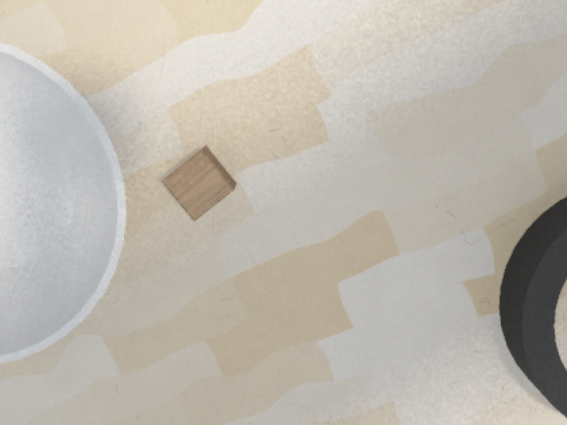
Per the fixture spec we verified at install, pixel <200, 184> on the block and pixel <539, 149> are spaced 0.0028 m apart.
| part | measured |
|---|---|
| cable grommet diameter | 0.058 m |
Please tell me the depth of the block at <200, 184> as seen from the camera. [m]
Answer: 0.239 m
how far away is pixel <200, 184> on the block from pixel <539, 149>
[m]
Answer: 0.0028 m can't be right. It looks like about 0.136 m.
